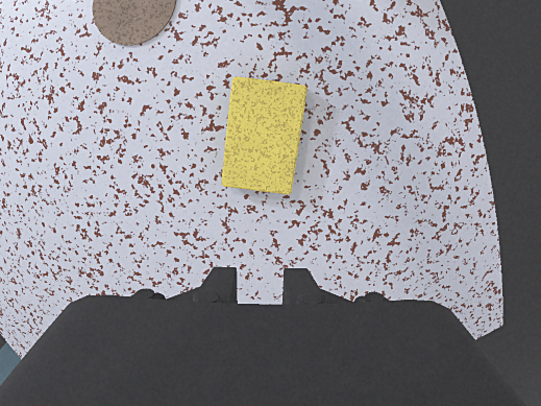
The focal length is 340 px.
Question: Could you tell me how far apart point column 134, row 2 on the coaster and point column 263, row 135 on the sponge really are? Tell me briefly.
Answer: About 20 cm.

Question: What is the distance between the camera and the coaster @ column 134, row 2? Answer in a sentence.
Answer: It's about 29 cm away.

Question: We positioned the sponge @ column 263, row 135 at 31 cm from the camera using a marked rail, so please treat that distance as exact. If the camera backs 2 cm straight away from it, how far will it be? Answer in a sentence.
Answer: It works out to 33 cm.

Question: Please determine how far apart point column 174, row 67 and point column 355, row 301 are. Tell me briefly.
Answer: Straight line: 30 cm.

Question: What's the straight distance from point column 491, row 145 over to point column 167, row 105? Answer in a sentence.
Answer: It comes to 139 cm.

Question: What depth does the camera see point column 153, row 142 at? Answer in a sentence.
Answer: That's 34 cm.

